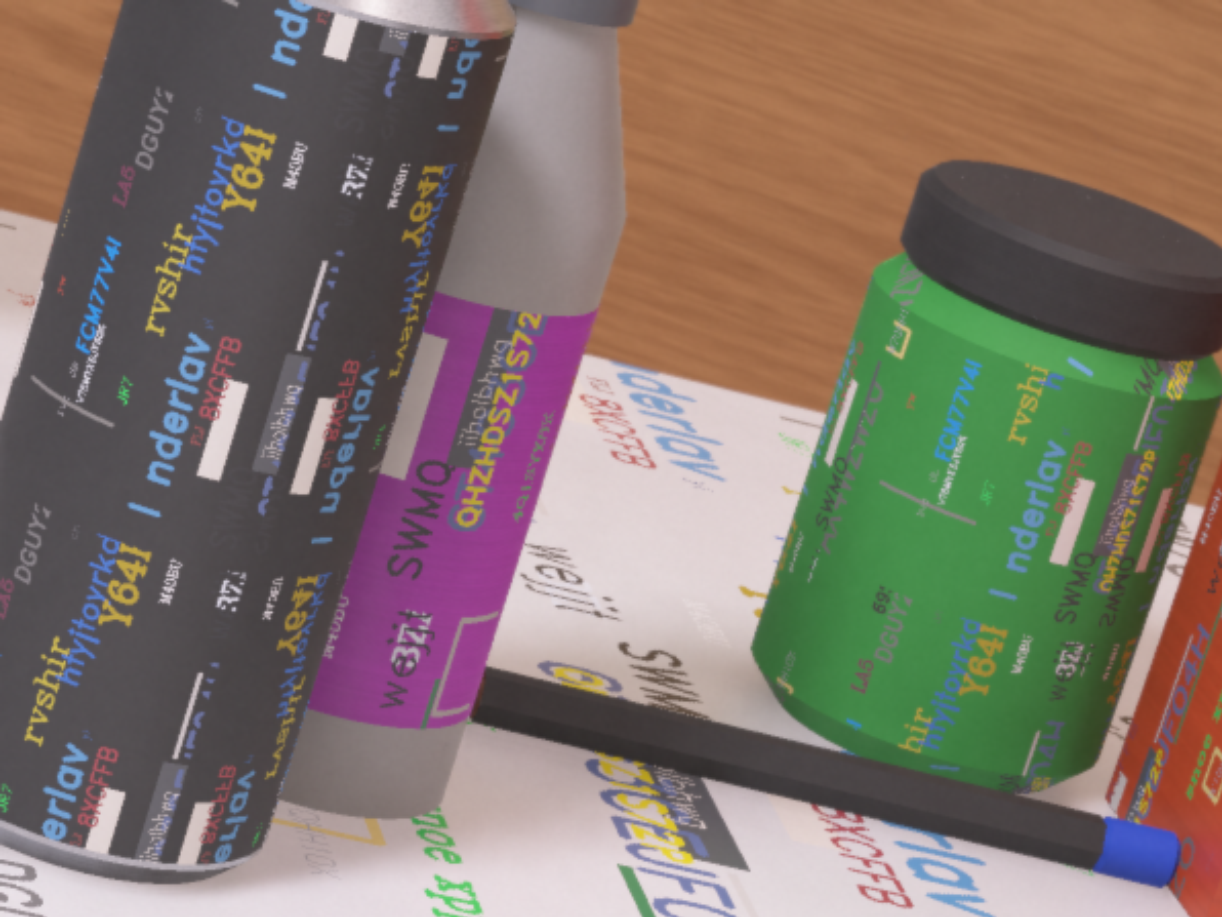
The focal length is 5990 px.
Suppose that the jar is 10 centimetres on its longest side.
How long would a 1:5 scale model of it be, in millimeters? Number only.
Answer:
20
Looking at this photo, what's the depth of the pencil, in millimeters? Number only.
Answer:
923
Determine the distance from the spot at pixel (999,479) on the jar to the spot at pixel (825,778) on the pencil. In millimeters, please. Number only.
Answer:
56
